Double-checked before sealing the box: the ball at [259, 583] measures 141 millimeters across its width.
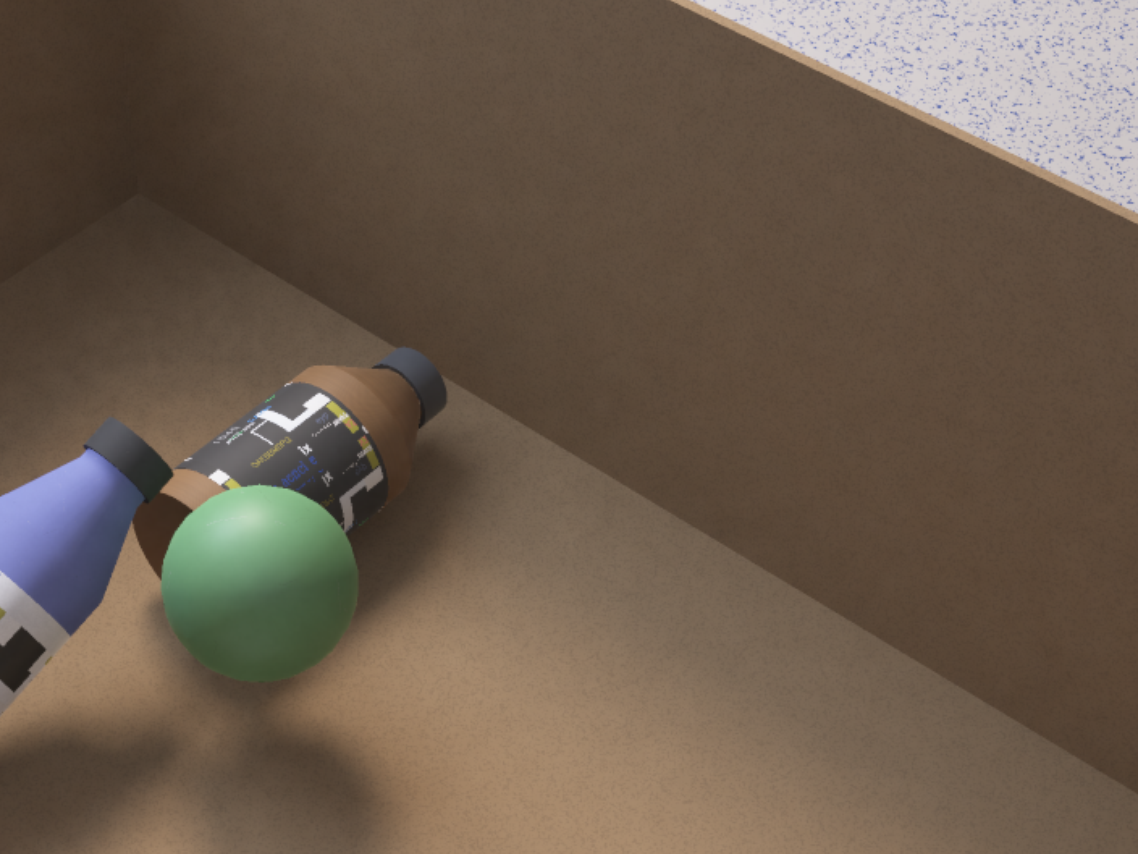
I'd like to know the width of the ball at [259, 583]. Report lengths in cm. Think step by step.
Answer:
Real span = 14.1 cm (given)
Answer: 14.1 cm
